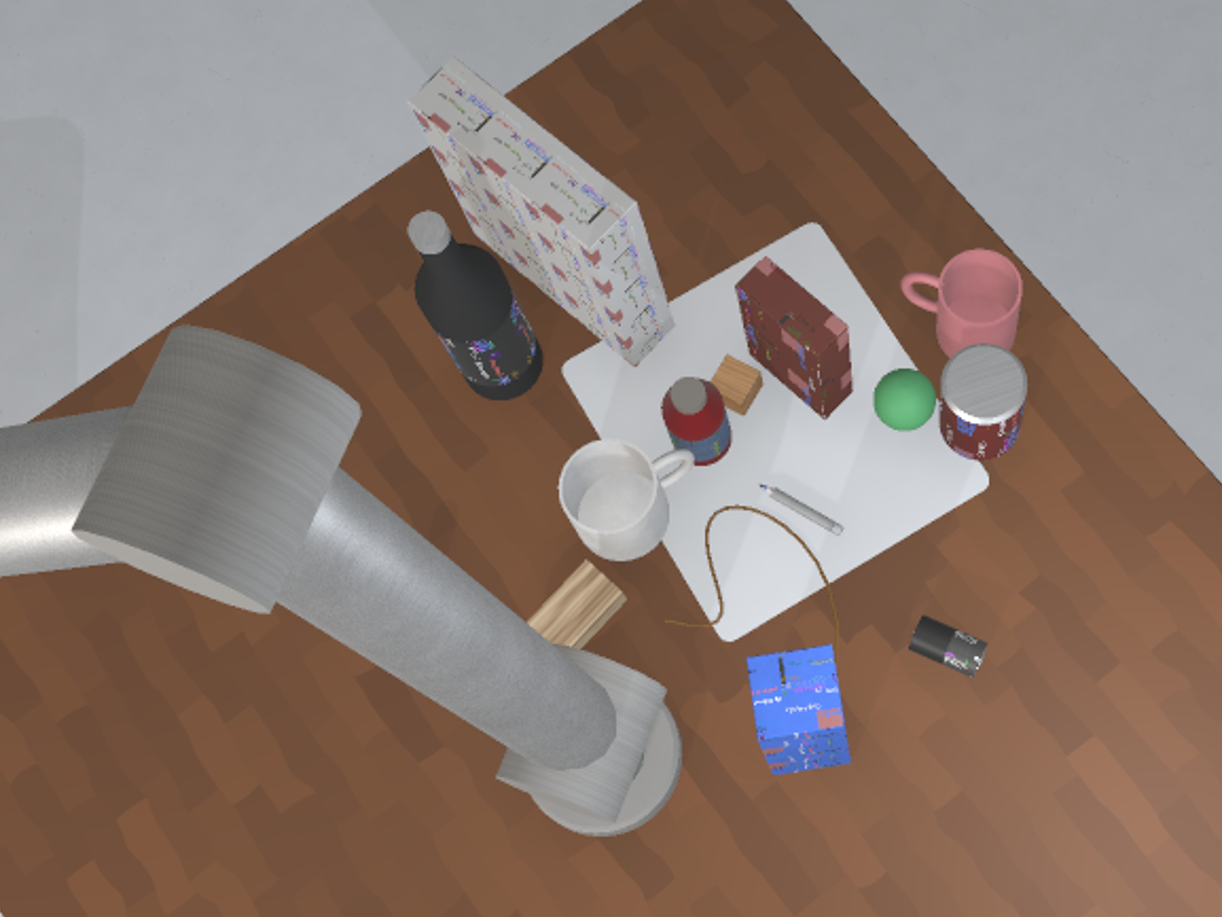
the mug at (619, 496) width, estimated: 0.3 ft.
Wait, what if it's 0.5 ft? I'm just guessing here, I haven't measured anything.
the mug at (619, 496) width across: 0.3 ft.
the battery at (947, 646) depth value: 5.3 ft.
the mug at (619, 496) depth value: 5.6 ft.
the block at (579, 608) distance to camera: 5.4 ft.
